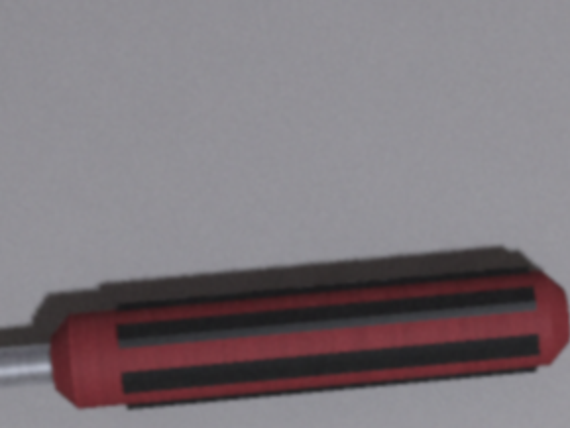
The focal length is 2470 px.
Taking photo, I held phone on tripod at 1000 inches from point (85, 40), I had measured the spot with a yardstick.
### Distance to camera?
That 1000 inches doesn't fit this picture. I'd estimate 14.5 inches.

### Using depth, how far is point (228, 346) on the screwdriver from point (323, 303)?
0.6 inches

